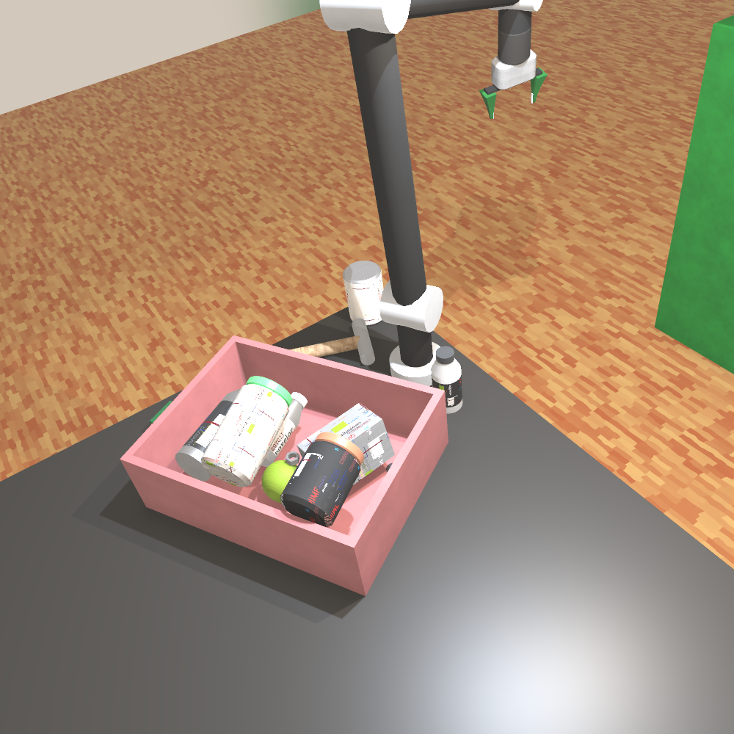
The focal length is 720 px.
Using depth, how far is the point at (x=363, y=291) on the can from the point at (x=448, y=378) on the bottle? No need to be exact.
It comes to 11 inches.
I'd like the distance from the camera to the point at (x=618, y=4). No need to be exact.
That's 193 inches.
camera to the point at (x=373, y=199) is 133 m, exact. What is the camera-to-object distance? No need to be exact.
That 133 m doesn't fit this picture. I'd estimate 133 inches.
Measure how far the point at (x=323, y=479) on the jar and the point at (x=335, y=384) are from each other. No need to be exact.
Roughly 11 inches.
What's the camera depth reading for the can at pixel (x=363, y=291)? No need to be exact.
It's roughly 53 inches from the lens.
